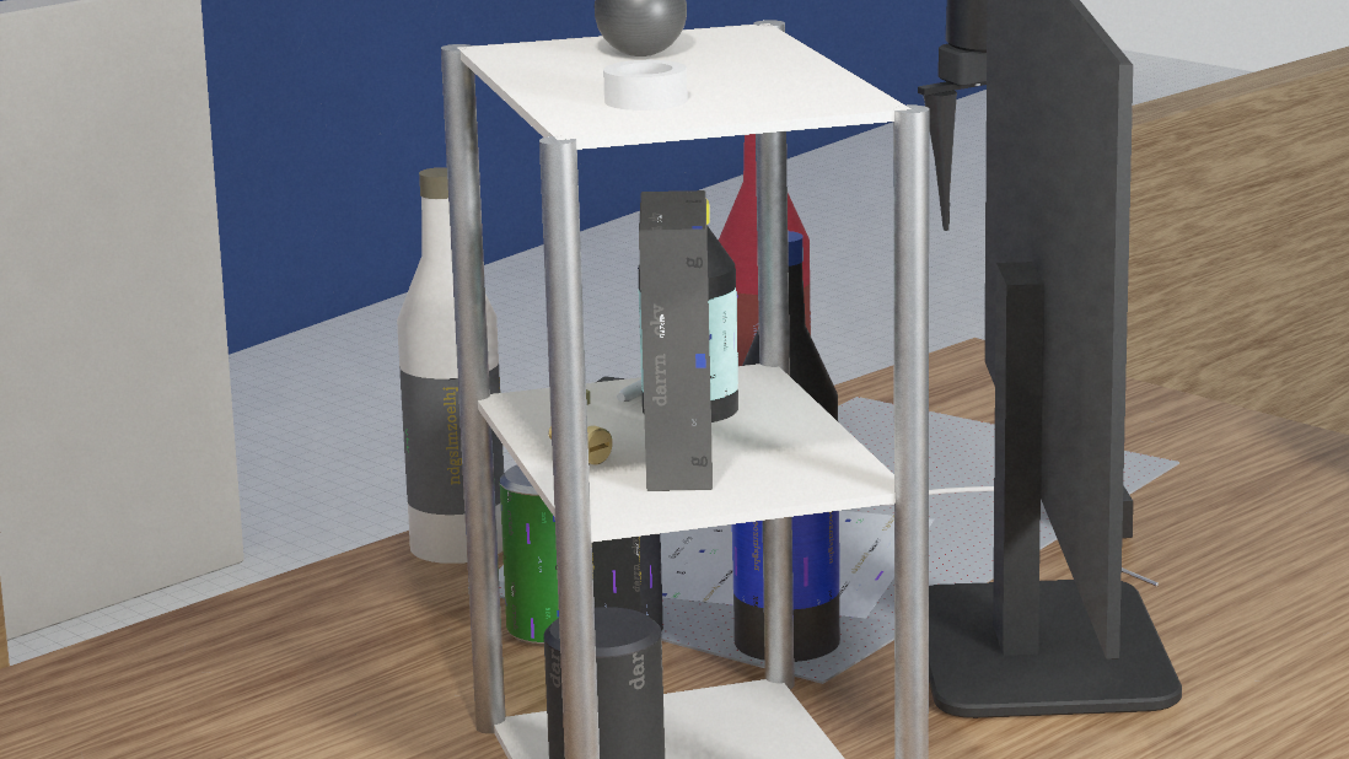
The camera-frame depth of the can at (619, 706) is 1.84 m.
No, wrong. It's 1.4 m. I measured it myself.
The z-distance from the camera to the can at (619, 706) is 1.4 m.
